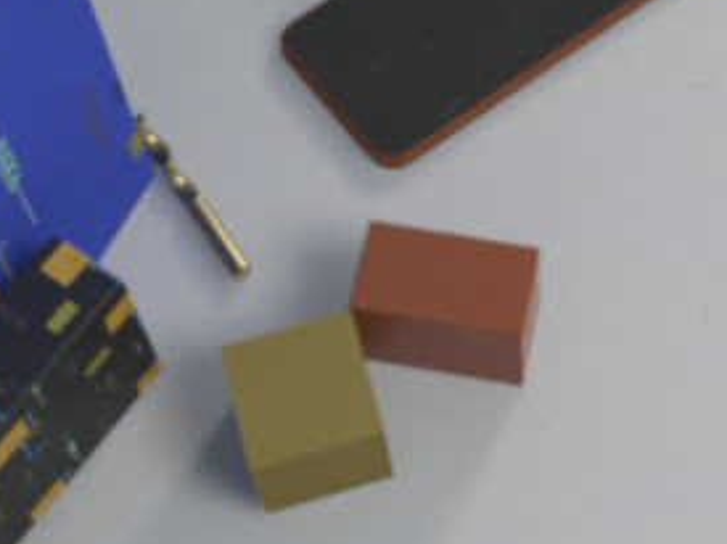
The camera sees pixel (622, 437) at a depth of 62 cm.
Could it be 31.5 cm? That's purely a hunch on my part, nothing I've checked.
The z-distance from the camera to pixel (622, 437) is 62 cm.
